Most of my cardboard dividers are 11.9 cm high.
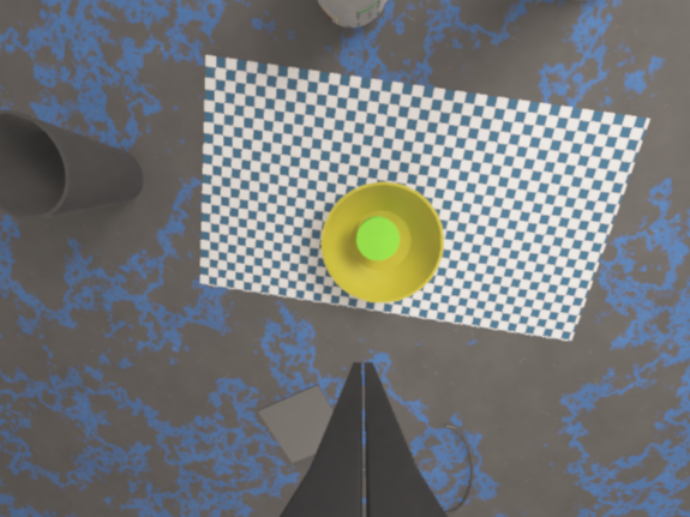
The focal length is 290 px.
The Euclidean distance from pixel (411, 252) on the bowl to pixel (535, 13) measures 26.5 cm.
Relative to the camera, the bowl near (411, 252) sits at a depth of 34.5 cm.
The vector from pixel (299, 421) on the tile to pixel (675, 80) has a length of 58 cm.
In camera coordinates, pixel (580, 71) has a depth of 30.4 cm.
